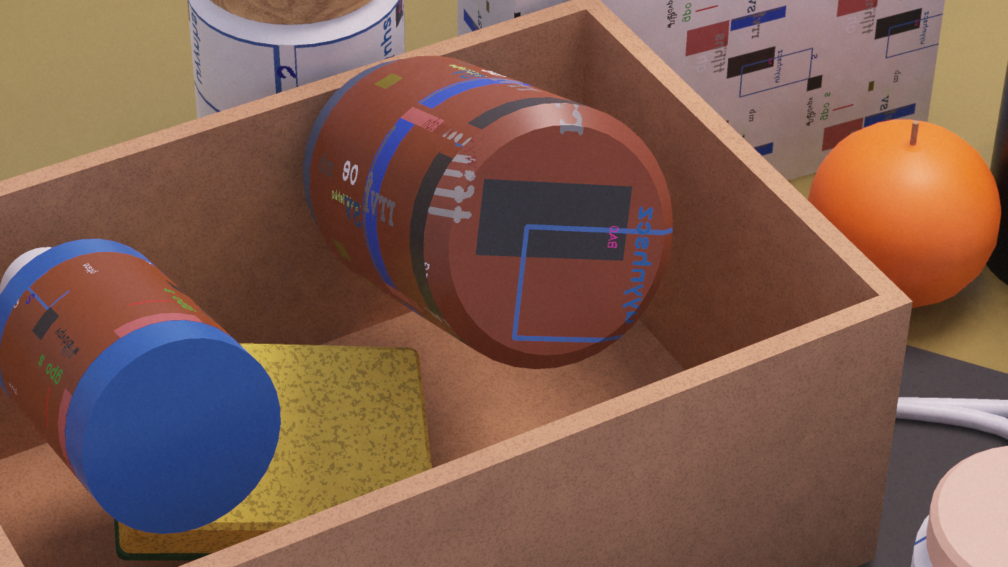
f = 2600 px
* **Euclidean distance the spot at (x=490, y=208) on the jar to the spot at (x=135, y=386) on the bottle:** 0.124 m
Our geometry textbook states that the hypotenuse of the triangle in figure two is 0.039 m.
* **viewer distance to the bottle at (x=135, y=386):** 0.761 m
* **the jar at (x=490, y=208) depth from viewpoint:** 0.802 m
